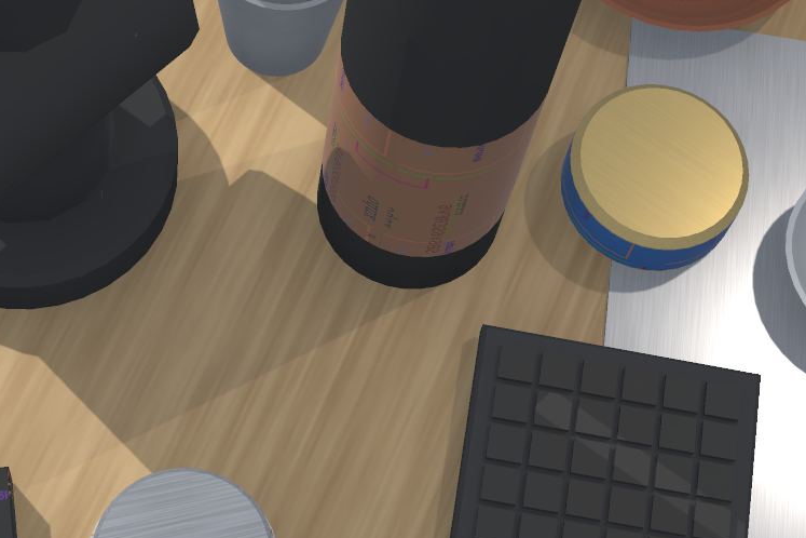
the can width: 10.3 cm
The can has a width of 10.3 cm.
